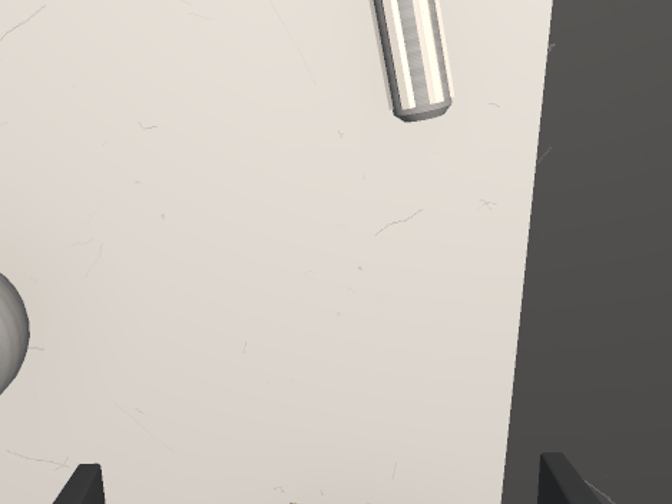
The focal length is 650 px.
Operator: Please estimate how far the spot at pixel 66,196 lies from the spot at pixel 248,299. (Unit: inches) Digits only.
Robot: 3
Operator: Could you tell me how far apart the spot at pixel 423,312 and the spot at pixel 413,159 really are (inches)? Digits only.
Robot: 2.3
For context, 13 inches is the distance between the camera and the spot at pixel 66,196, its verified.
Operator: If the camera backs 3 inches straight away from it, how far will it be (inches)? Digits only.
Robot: 16
